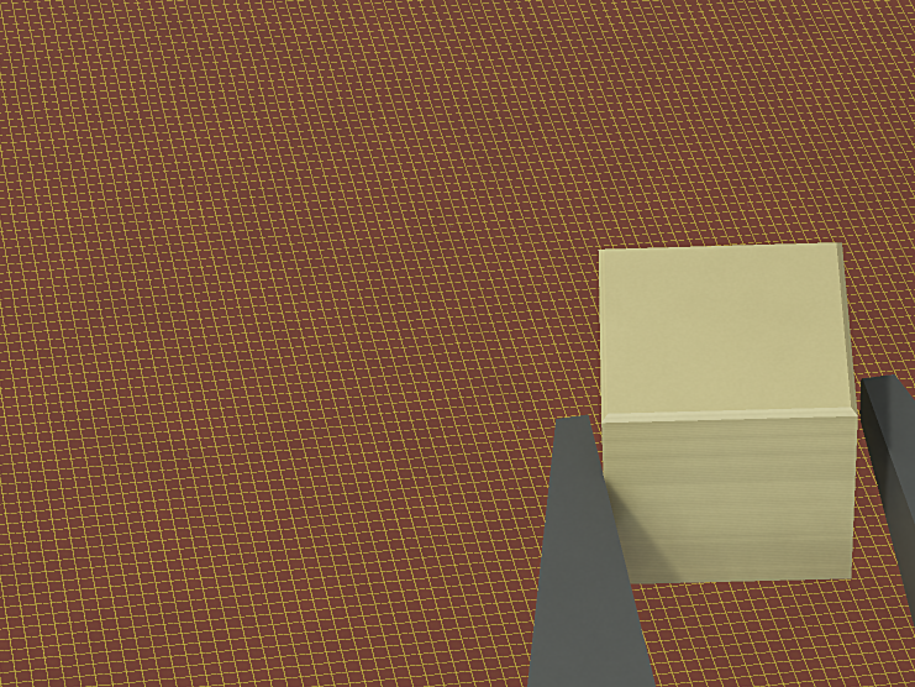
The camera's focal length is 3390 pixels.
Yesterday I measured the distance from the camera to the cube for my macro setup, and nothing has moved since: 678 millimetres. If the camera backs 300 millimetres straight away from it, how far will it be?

That would be 978 millimetres.

